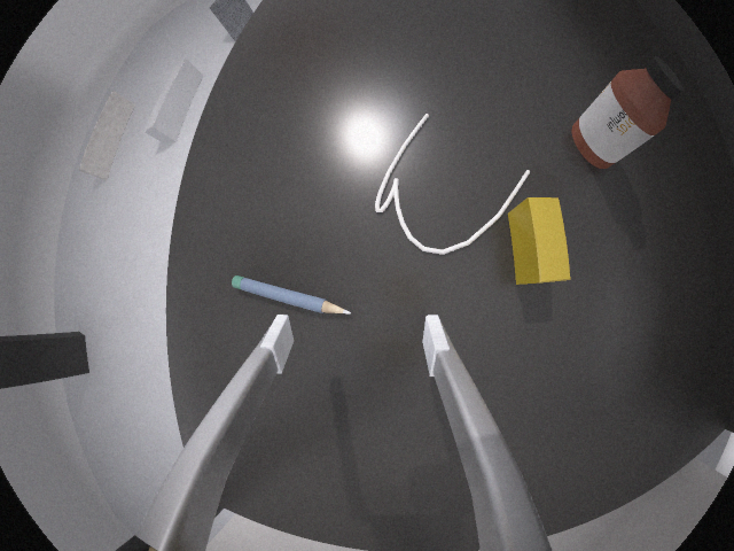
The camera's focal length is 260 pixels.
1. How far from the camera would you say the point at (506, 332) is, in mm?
approx. 169mm
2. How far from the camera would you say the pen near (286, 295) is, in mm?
approx. 185mm
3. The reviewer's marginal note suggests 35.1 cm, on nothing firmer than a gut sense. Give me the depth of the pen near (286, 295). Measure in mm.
approx. 185mm
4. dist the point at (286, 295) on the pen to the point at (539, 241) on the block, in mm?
approx. 177mm
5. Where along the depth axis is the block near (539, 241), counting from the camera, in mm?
approx. 132mm
